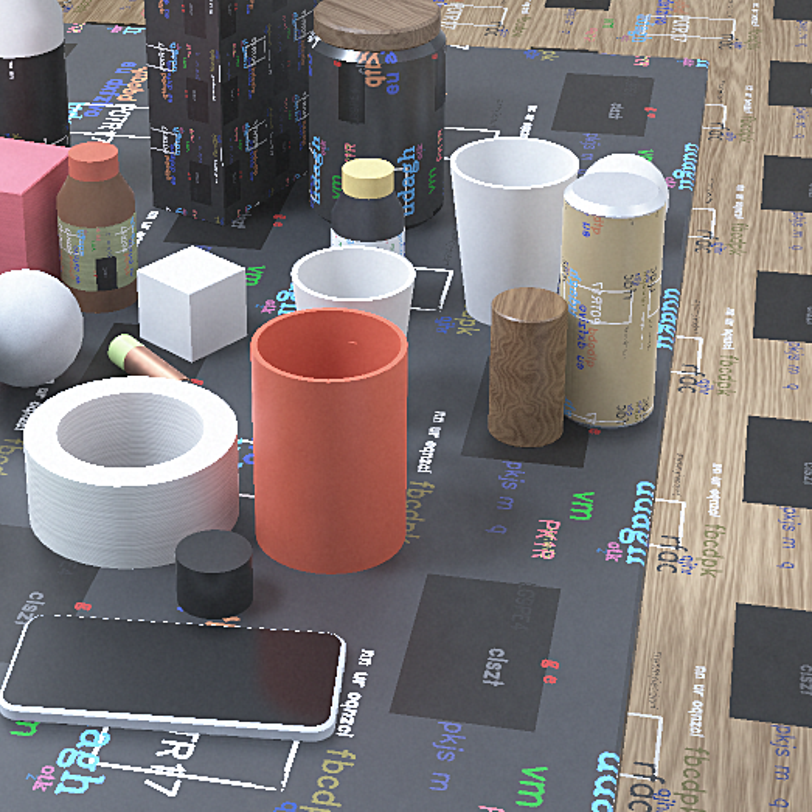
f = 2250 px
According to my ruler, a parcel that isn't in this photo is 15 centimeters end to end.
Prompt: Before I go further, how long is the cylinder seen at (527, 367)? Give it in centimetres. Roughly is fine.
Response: Approximately 9 centimeters

